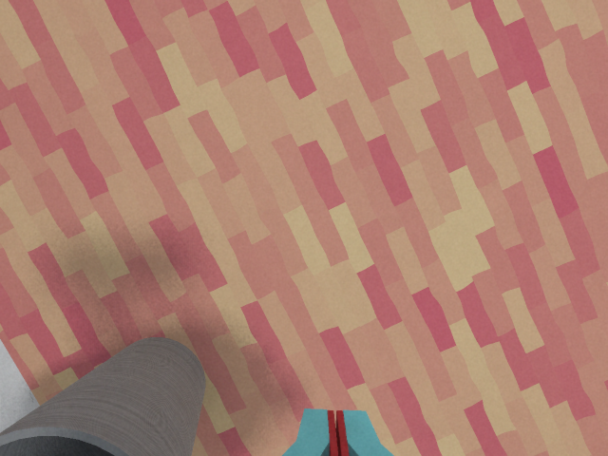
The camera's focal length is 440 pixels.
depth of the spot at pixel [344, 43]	225mm
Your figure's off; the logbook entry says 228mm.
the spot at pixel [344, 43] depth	228mm
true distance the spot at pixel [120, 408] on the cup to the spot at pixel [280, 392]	109mm
